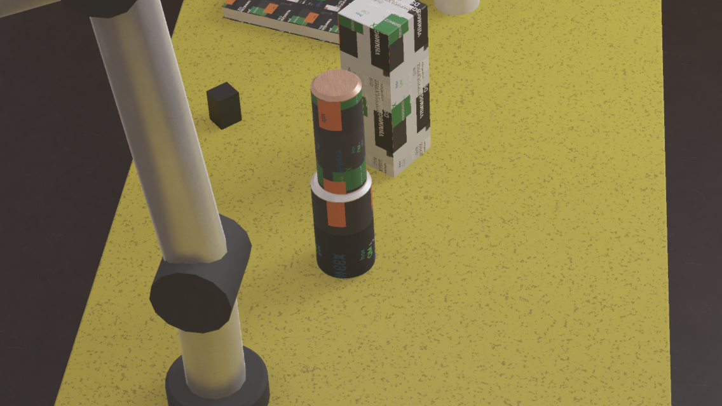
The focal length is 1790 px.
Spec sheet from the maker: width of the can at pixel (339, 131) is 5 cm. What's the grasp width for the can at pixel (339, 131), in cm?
5
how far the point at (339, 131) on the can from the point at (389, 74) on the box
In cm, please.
18
